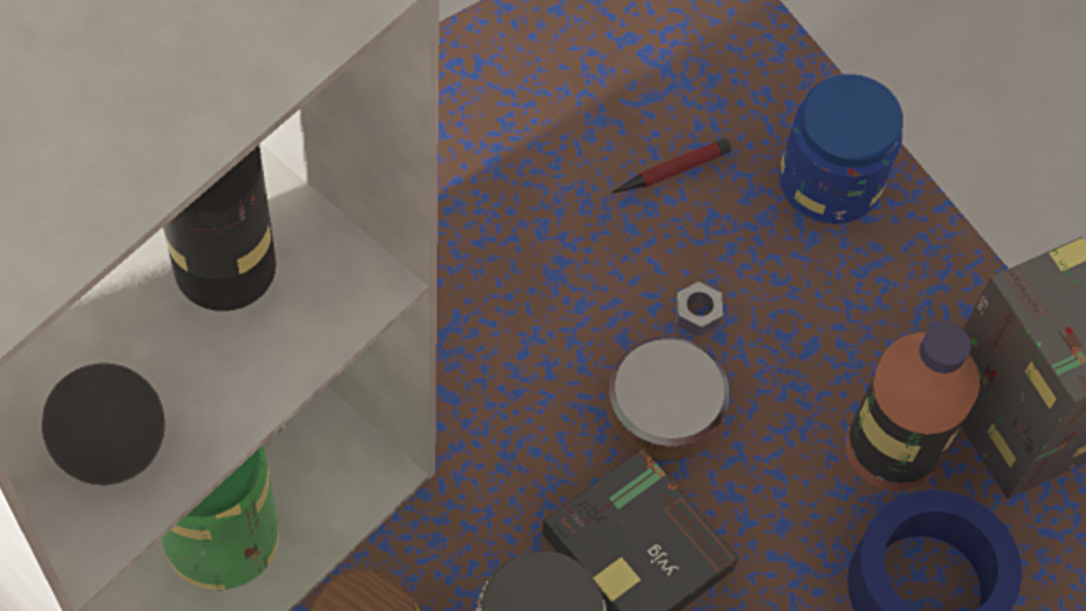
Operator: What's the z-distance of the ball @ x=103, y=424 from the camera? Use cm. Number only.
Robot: 107
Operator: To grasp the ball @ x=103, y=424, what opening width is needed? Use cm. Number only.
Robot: 6.5
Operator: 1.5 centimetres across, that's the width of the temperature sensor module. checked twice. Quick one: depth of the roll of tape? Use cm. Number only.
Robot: 139.6
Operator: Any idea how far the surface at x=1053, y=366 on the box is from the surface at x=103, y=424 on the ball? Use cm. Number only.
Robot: 61.3
